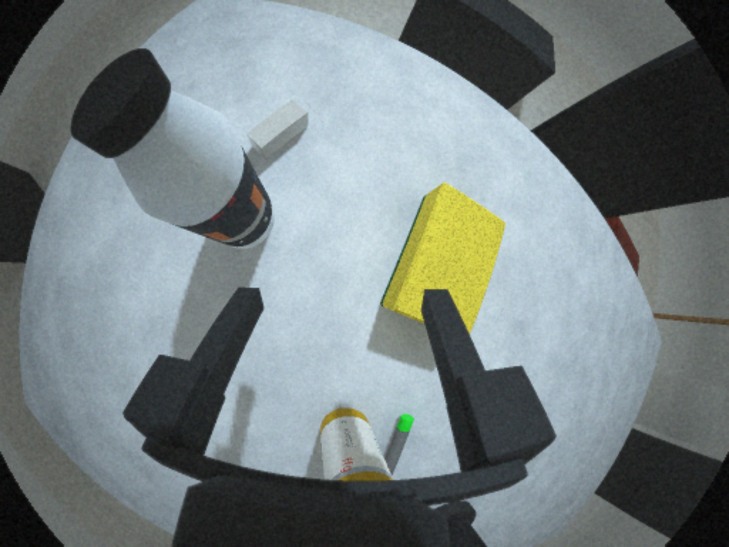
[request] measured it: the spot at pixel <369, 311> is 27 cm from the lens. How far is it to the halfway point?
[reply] 13.5 cm
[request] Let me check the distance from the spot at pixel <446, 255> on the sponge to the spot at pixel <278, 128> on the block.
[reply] 21.6 cm
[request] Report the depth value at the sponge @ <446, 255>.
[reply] 23.3 cm
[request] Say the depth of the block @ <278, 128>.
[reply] 22.4 cm
